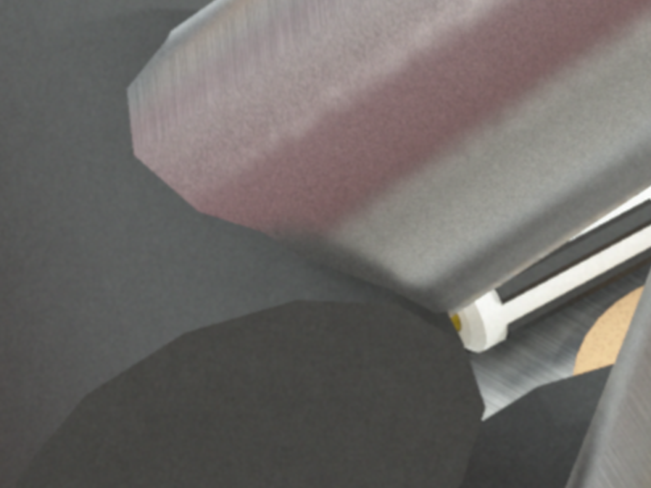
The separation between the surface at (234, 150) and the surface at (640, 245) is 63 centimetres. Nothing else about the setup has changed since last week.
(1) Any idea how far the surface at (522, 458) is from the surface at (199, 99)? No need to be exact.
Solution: ~23 centimetres
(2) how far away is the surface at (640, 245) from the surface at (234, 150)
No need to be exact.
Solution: 63 centimetres
